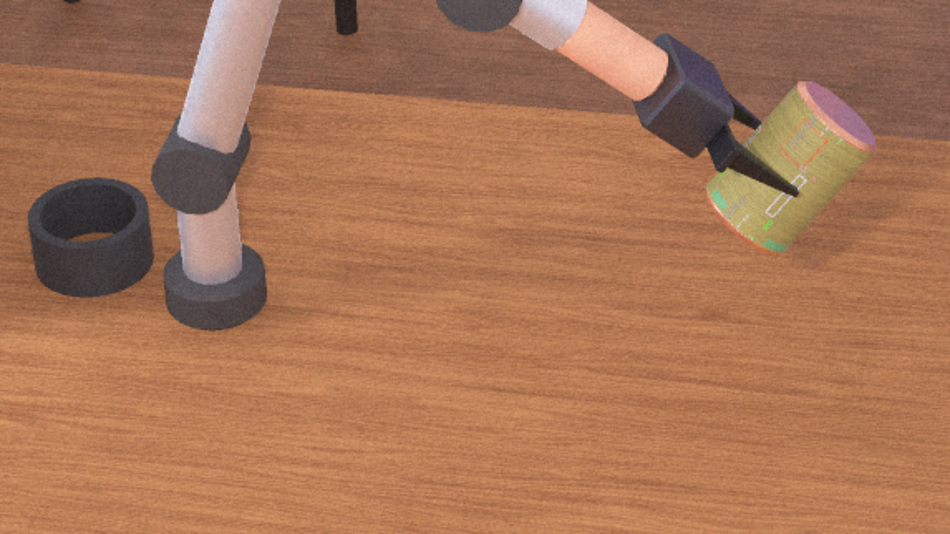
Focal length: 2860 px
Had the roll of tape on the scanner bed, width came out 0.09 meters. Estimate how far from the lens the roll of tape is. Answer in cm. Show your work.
Real size = 9.0 cm (given)
Endpoints: (31, 246), (149, 229)
Size in pixels = sqrt((149 - 31)**2 + (246 - 229)**2) = 119 px
Distance = focal length * real size / size in pixels = 2860 * 9.0 / 119 = 216.3 cm
